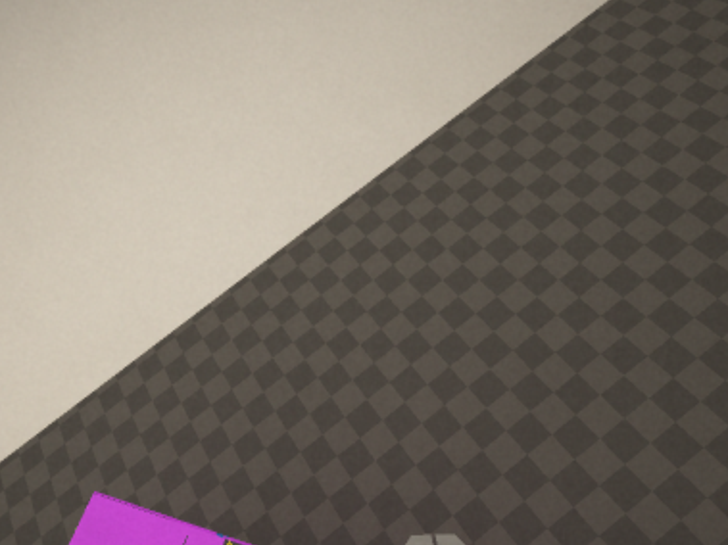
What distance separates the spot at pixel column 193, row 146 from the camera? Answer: 1857 mm
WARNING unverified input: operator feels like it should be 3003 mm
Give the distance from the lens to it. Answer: 1857 mm
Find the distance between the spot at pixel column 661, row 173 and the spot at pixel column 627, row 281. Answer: 64 mm
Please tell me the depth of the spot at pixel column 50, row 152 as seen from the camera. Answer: 2087 mm
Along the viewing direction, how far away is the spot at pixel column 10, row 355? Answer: 1639 mm
